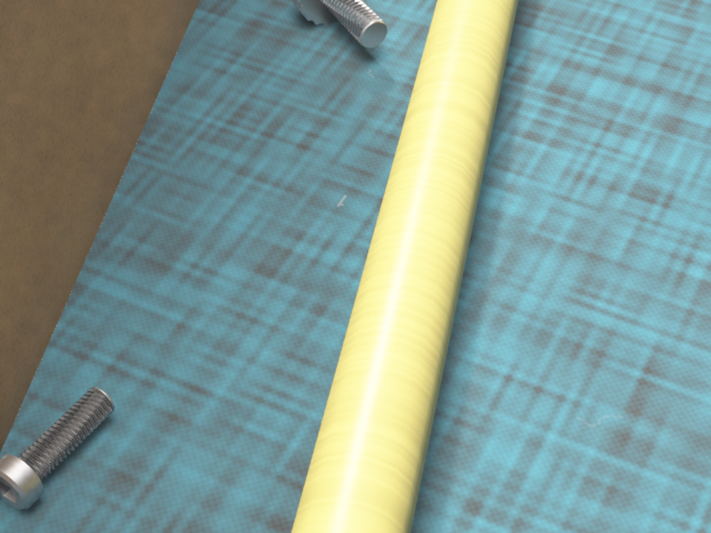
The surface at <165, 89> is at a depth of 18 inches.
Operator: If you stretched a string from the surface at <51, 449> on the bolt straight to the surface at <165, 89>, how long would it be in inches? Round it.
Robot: Straight line: 6 inches.
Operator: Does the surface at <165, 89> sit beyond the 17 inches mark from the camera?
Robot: yep
